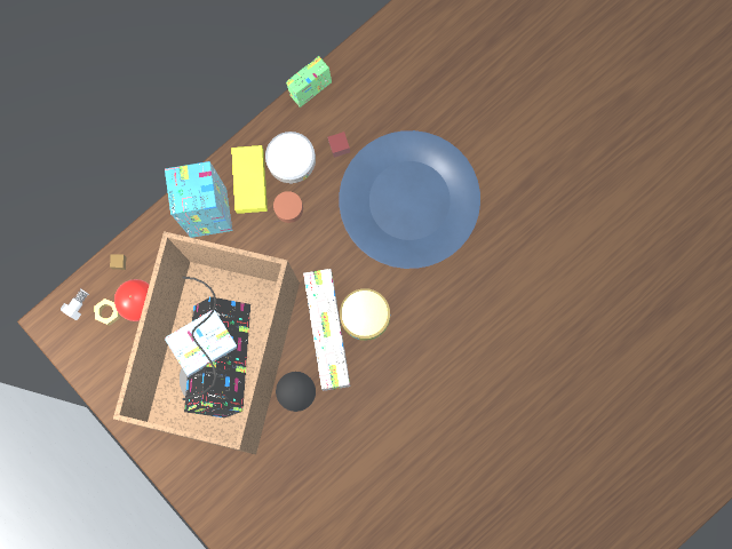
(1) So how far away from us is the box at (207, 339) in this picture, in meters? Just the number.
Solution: 2.14
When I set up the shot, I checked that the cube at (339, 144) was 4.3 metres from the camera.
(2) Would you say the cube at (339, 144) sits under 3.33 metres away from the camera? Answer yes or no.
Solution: No
